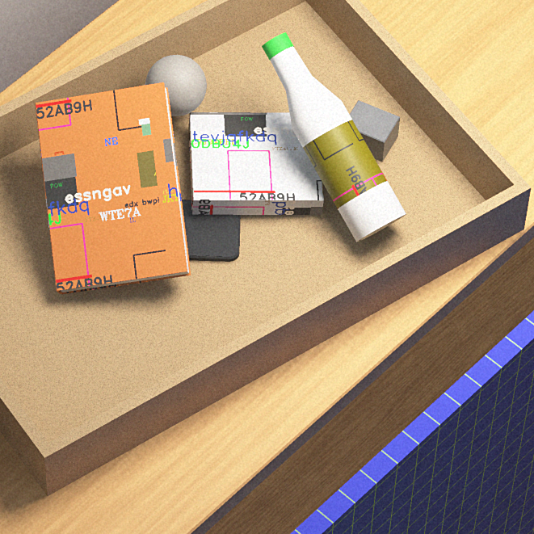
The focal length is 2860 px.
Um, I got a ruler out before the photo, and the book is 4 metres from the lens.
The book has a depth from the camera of 4 metres.
